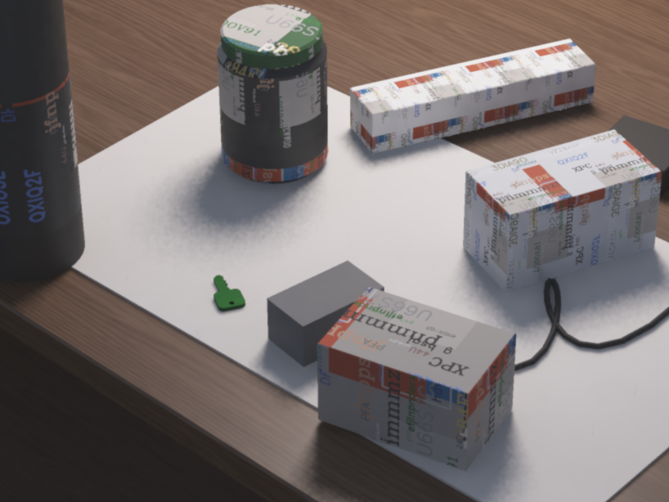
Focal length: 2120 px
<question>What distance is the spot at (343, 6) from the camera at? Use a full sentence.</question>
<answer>In camera coordinates, the spot at (343, 6) has a depth of 1.91 meters.</answer>
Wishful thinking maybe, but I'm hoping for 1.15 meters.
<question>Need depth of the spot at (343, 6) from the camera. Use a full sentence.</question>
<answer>The spot at (343, 6) has a depth from the camera of 1.91 meters.</answer>
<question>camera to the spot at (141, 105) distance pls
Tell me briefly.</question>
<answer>The scene depth at the spot at (141, 105) is 1.78 meters.</answer>
